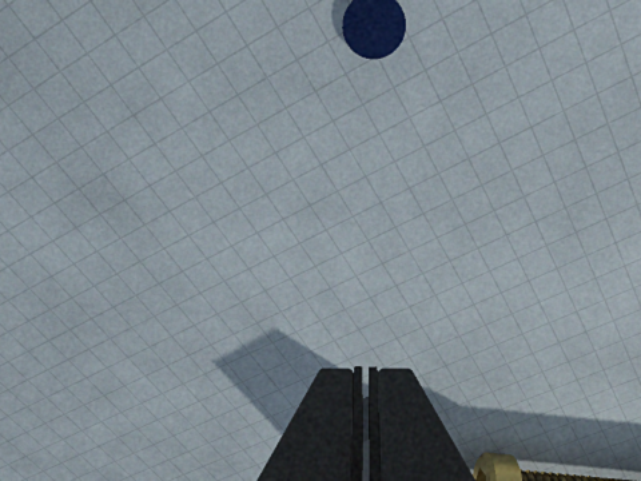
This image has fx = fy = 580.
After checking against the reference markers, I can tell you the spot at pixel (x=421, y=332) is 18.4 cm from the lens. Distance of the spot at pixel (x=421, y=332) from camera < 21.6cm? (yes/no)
Yes
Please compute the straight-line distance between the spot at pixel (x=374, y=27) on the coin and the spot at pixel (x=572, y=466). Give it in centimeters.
17.1
